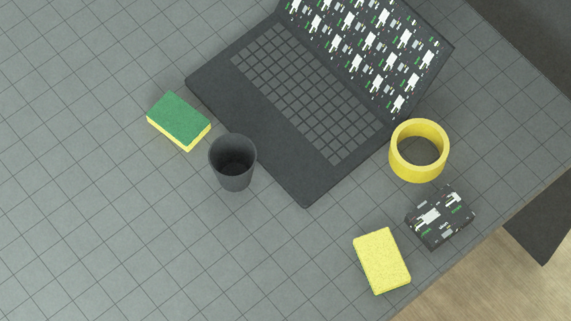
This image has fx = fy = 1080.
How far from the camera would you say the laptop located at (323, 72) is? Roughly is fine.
1.8 m.
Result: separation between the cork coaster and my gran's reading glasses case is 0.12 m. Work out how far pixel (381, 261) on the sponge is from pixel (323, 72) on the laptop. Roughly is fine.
0.3 m.
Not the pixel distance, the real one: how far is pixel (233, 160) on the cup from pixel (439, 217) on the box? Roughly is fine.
0.3 m.
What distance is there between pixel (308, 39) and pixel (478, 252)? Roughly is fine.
1 m.
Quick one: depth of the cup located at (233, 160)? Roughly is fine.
1.8 m.
